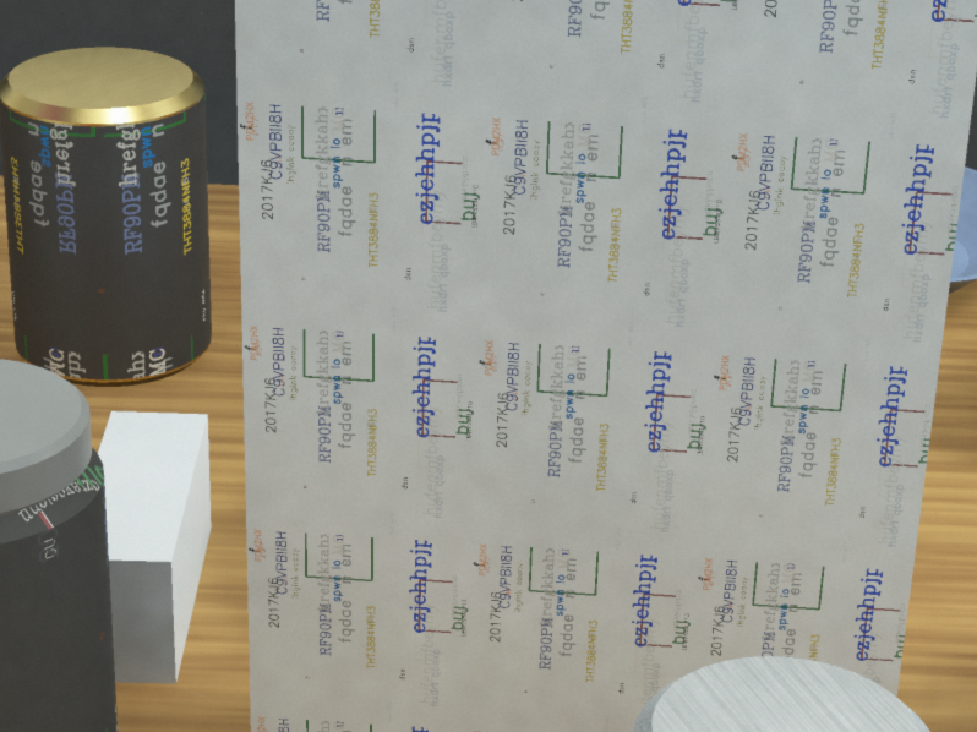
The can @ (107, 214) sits 86.6cm from the camera.
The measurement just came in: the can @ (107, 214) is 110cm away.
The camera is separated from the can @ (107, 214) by 110cm.
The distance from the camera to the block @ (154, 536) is 92cm.
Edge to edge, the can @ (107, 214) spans 9.2cm.
